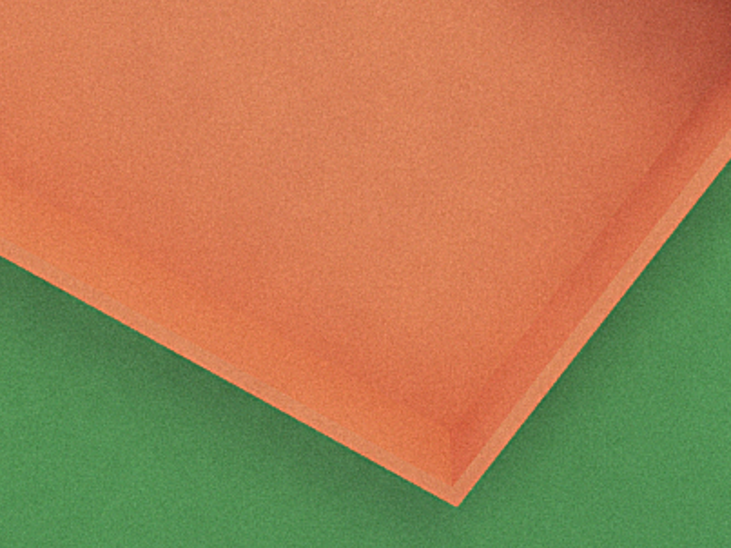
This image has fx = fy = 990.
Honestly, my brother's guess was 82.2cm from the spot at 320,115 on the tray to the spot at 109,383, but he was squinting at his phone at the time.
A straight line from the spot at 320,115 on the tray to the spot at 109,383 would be 10.3cm long.
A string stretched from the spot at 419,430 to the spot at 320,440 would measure 3.4cm.
